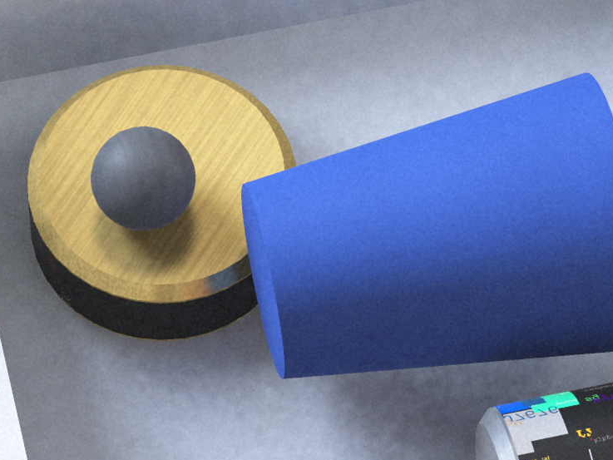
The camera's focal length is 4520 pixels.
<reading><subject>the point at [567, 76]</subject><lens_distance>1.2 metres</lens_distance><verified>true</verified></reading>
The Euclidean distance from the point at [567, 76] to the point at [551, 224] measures 0.1 metres.
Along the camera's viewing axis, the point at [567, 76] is 1.2 metres out.
